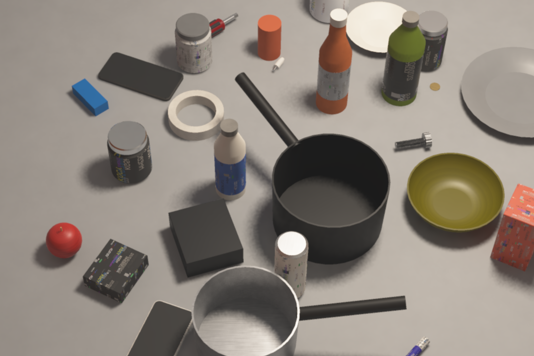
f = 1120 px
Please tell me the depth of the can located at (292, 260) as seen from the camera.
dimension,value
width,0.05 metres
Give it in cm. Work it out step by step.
Real size ≈ 5.0 cm (from the question)
Edges: (274, 264), (306, 265)
Apparent size = √((306 - 274)² + (265 - 264)²) = 32 px
Distance from the camera = focal length × real size / apparent size = 1120 × 5.0 / 32 = 175.0 cm
